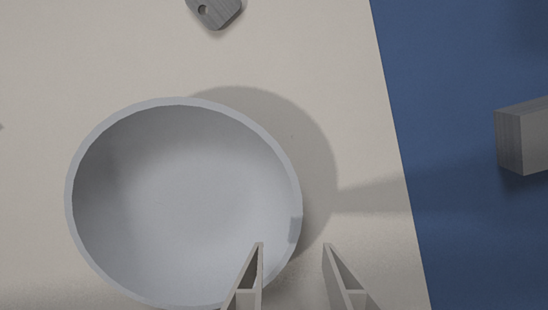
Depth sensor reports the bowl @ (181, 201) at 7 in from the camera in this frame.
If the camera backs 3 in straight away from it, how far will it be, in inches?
10 in.
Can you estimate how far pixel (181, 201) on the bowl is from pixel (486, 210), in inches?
7 in.
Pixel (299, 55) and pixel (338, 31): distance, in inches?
1 in.
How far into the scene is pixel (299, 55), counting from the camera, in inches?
6 in.
